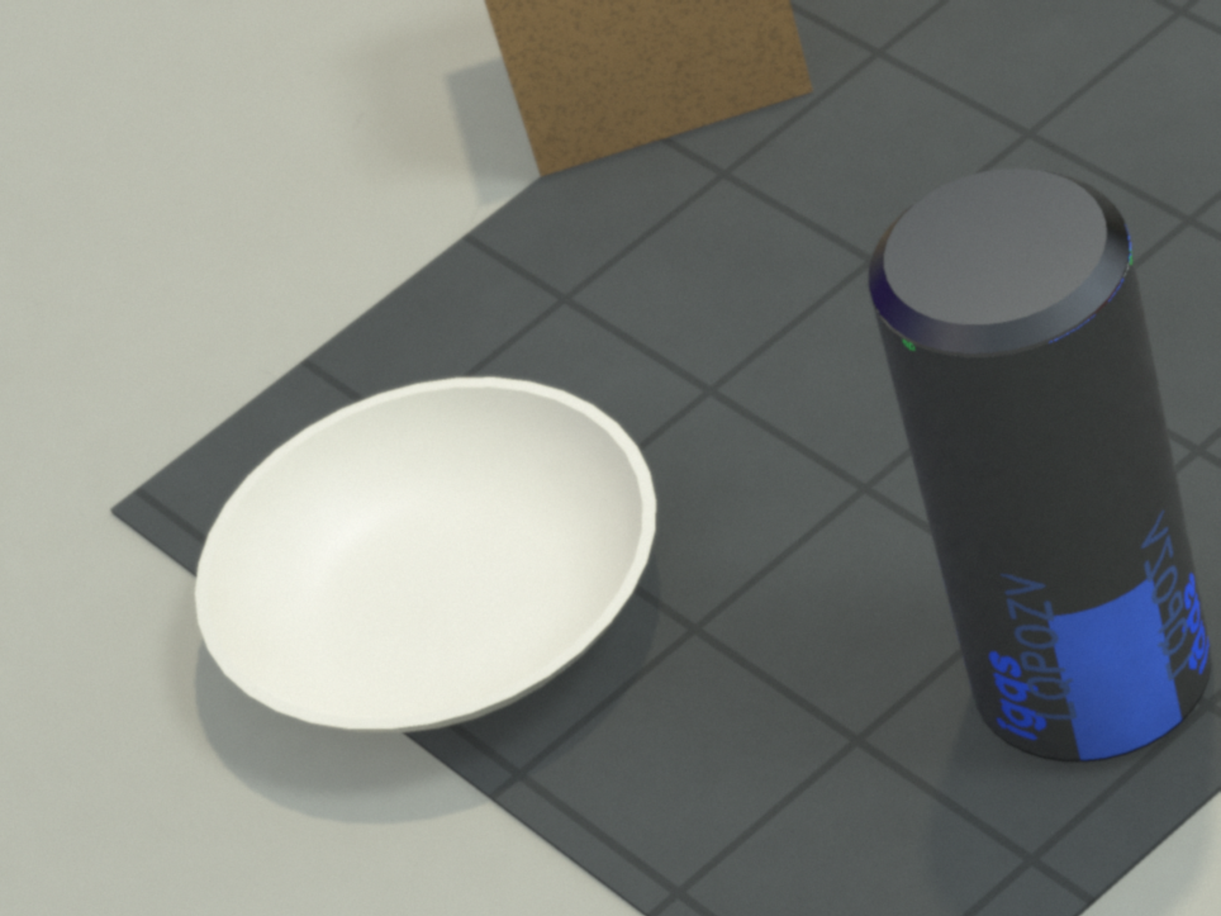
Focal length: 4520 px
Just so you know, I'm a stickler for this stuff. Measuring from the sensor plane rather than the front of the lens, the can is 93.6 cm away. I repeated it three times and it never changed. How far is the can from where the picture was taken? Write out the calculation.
Depth = 93.6 cm (from the question)
So the depth is 93.6 cm.
